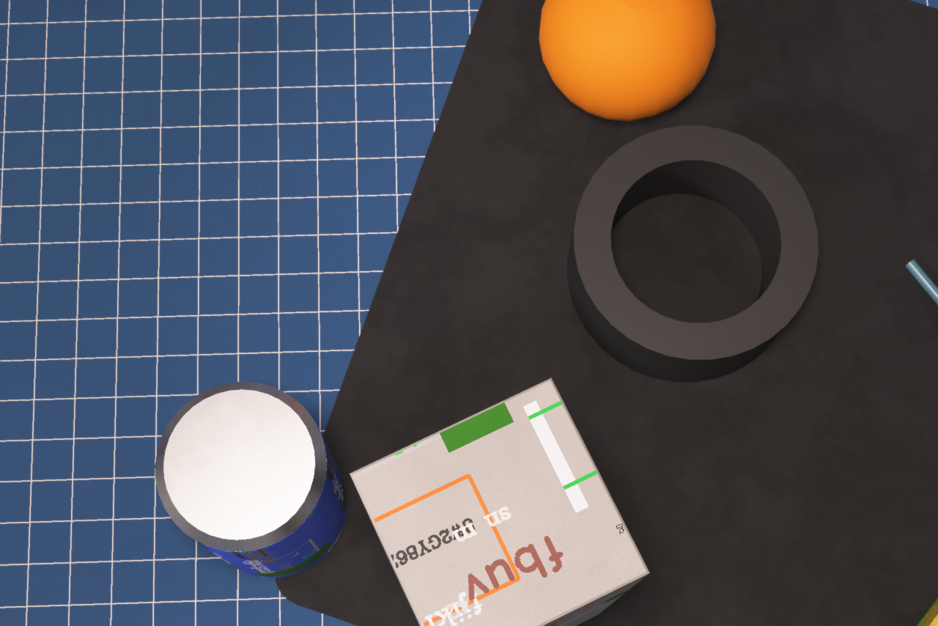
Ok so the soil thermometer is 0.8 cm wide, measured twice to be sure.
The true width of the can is 6.5 cm.
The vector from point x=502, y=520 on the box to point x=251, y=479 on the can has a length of 13.1 cm.
